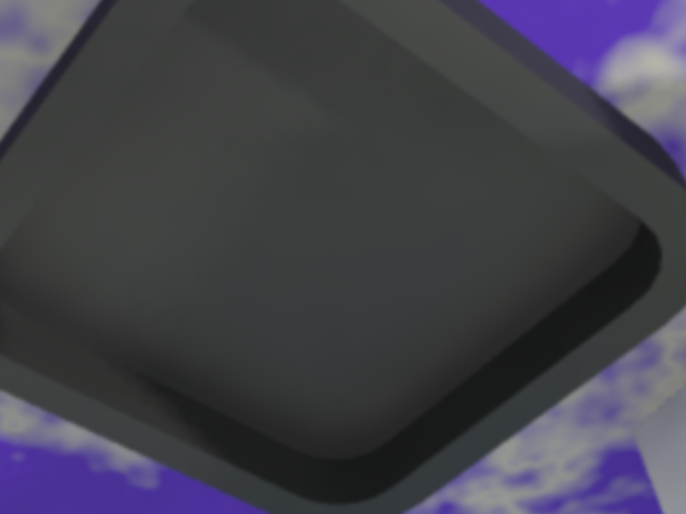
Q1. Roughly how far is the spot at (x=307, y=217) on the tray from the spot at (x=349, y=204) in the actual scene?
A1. 0.7 centimetres

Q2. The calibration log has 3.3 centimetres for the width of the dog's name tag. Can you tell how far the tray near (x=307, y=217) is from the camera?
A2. 14.9 centimetres

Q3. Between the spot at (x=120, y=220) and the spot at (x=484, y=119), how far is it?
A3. 5.8 centimetres

